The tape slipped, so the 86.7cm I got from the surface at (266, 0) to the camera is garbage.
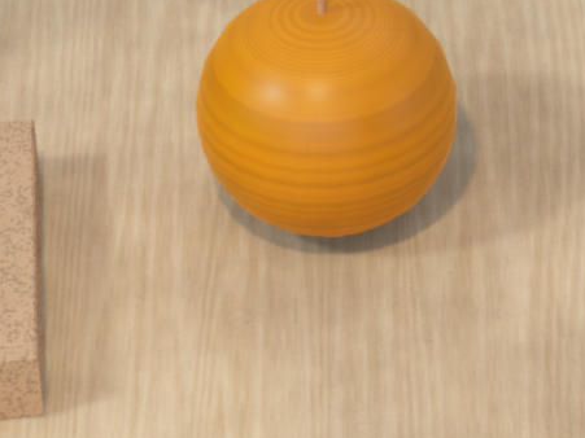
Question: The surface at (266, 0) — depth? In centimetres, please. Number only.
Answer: 116.6

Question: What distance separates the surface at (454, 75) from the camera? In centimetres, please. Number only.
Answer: 124.2

